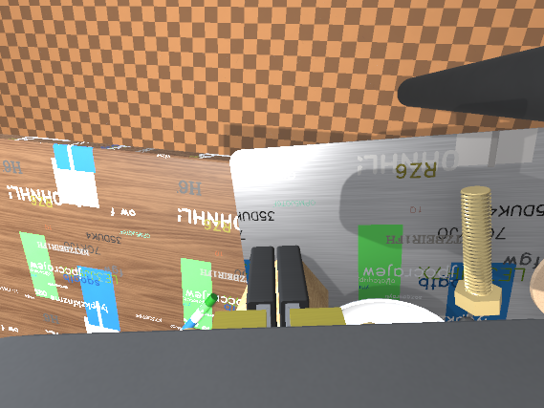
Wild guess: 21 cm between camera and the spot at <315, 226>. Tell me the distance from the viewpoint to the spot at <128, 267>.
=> 34.4 cm
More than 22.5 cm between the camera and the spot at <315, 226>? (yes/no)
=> yes
